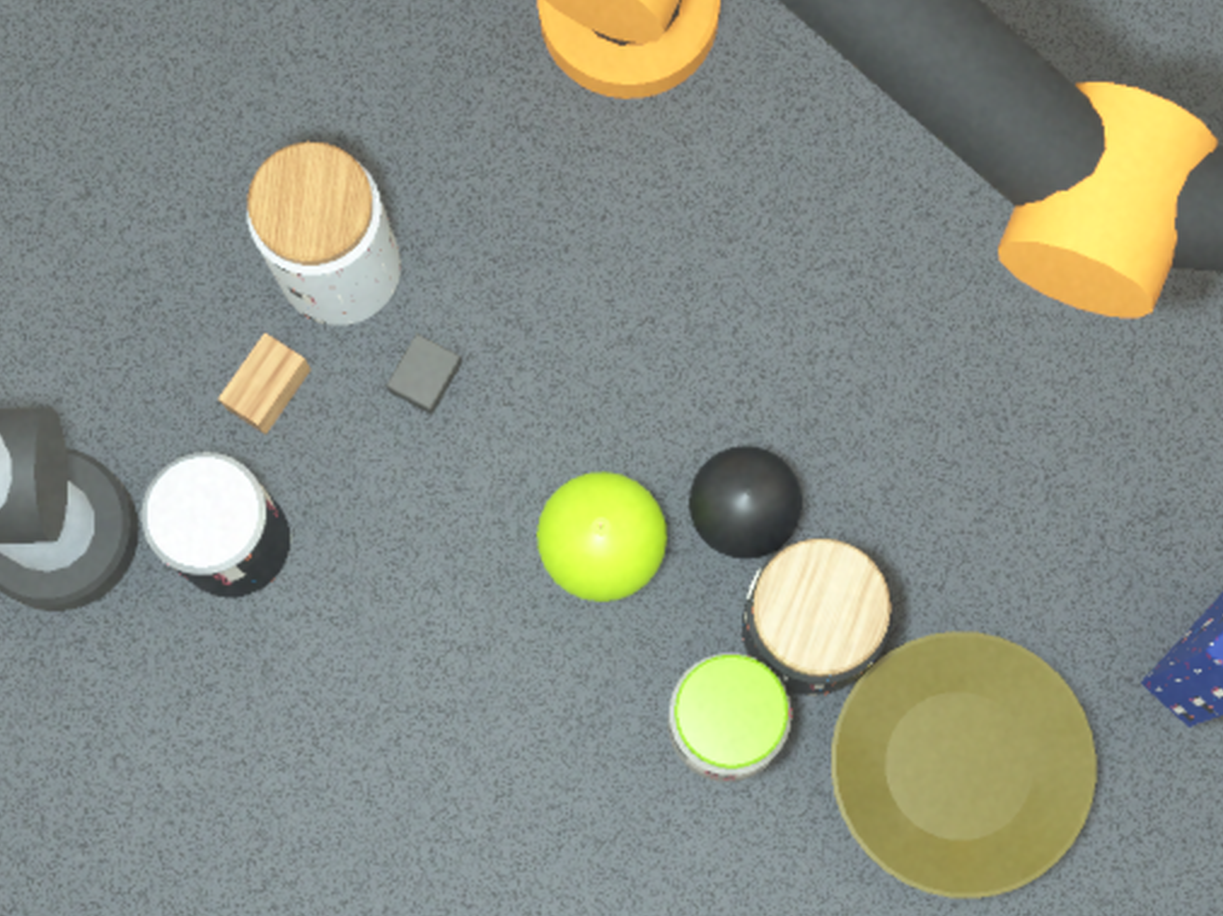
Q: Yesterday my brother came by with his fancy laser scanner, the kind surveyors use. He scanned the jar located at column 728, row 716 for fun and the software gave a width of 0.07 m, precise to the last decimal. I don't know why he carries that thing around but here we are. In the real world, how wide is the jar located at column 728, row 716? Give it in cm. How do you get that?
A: True size ≈ 7.0 cm (from the question)
So the width is 7.0 cm.
